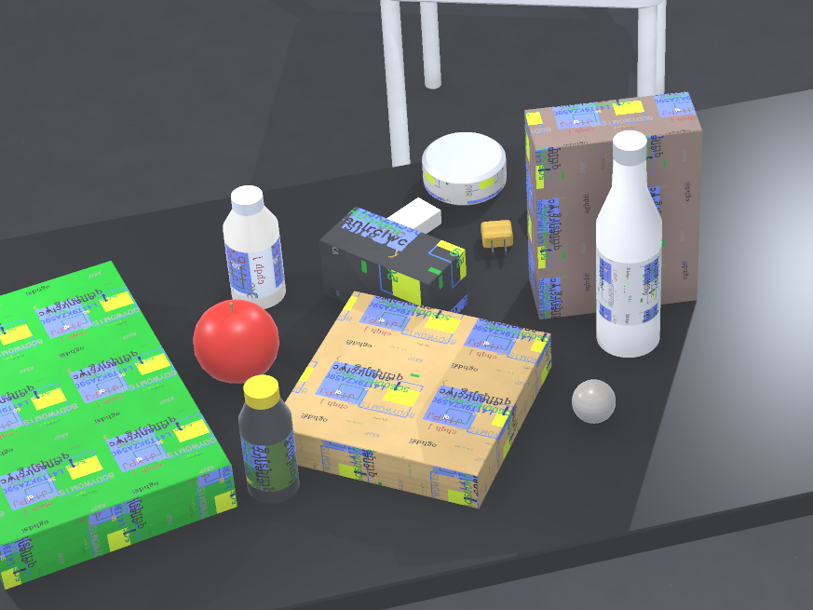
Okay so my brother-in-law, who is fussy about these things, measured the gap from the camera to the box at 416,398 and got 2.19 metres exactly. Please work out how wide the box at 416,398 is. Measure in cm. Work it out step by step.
Distance from the camera ≈ 219.0 cm (as stated)
Edges: (305, 371), (521, 422)
Size in the image = √((521 - 305)² + (422 - 371)²) = 222 px
Focal length ≈ 2420 px
Actual size = distance from the camera × size in the image / focal length = 219.0 × 222 / 2420 = 20.1 cm
